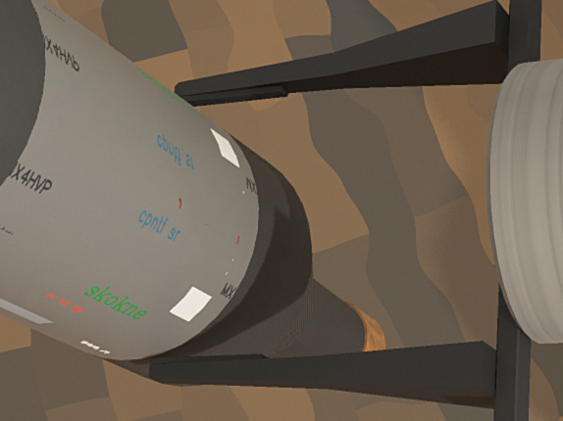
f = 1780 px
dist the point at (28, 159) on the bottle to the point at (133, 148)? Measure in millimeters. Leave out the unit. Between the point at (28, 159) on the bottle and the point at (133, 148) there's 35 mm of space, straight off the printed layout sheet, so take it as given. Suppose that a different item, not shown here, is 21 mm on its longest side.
35
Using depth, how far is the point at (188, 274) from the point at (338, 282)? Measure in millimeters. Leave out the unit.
259
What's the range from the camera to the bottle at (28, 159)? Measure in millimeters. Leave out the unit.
343
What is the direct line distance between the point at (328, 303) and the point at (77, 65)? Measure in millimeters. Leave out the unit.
168
